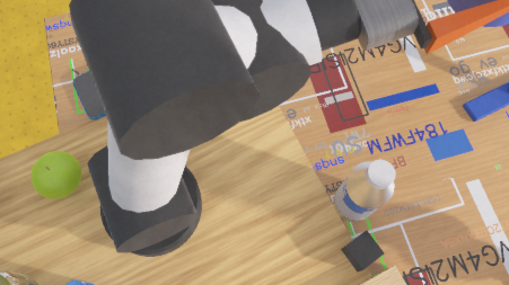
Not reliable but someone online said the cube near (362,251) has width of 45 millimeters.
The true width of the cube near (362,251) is 40 millimeters.
